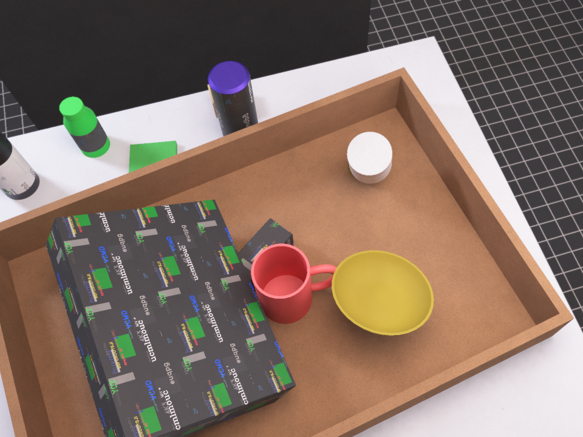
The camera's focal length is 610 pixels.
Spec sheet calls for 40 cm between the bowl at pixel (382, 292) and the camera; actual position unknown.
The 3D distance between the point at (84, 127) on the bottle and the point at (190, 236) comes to 24 cm.
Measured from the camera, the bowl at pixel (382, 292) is 72 cm away.
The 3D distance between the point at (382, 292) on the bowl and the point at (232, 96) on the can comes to 31 cm.
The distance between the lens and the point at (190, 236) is 72 cm.
